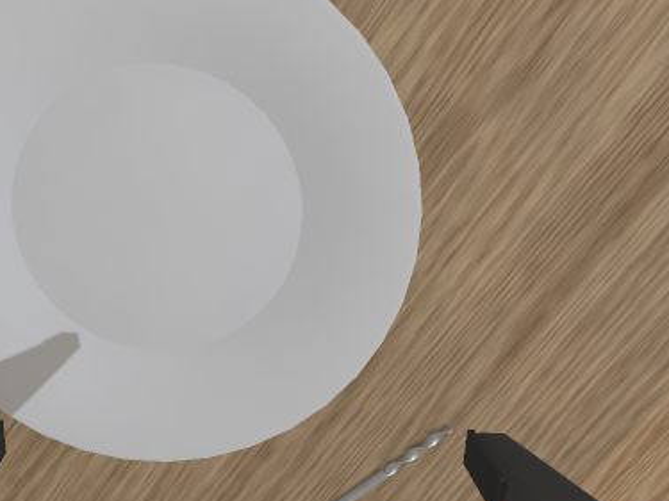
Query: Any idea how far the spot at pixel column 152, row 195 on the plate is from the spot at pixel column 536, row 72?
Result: ~17.2cm
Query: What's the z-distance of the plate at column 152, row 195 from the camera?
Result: ~26cm
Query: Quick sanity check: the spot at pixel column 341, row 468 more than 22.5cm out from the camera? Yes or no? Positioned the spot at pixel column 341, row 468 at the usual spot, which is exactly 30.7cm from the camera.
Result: yes
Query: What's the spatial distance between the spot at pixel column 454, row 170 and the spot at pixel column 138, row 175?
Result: ~13.8cm
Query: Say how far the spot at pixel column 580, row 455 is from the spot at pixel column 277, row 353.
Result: ~15.8cm
